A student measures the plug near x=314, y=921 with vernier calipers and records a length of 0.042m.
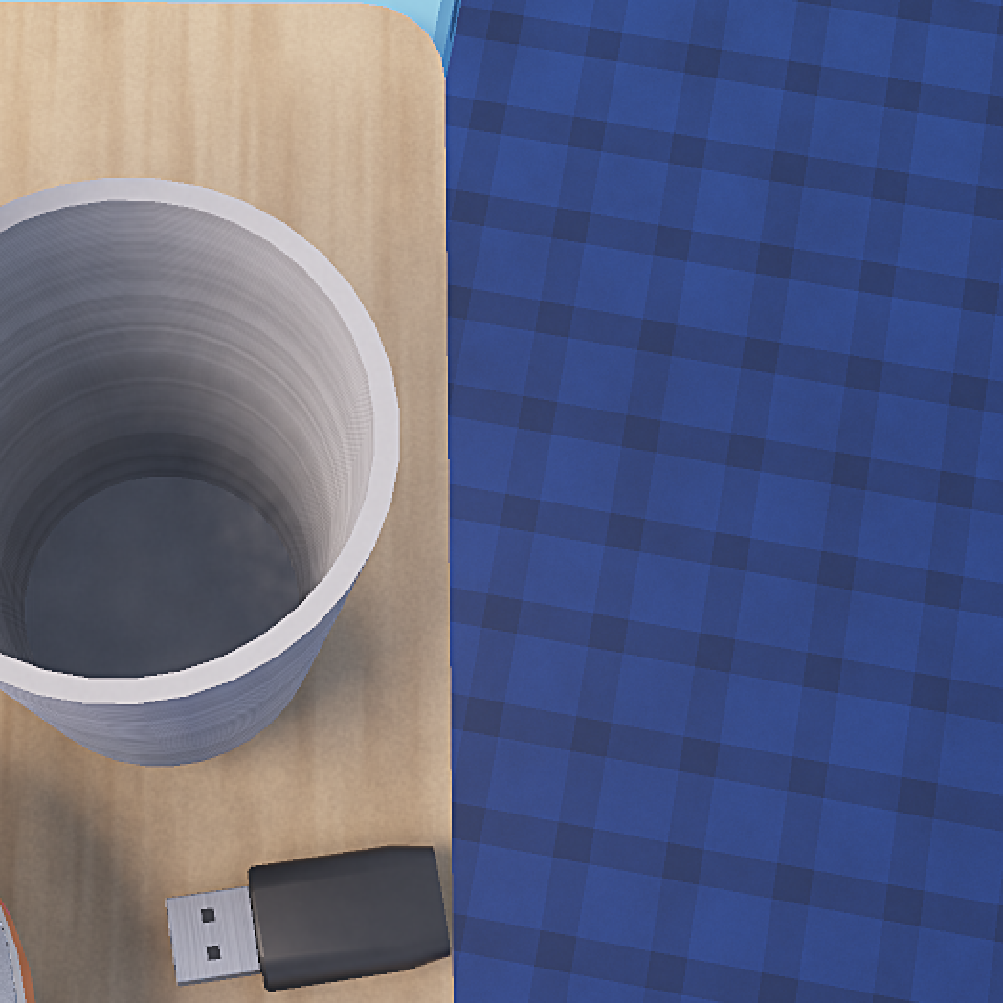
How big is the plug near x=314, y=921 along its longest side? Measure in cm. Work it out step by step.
Actual size = 4.2 cm (from the question)
So the length is 4.2 cm.
